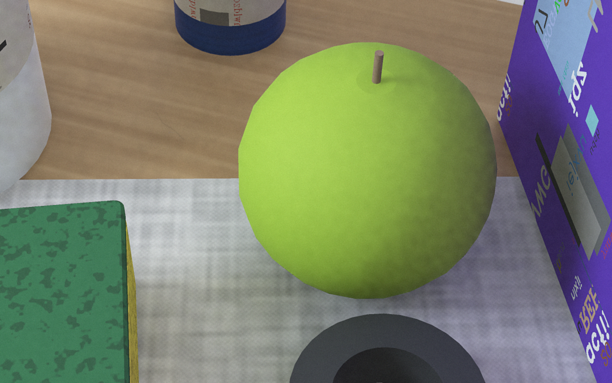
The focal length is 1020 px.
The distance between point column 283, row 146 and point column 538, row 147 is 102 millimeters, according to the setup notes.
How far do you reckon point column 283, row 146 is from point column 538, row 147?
I get 102 millimeters.
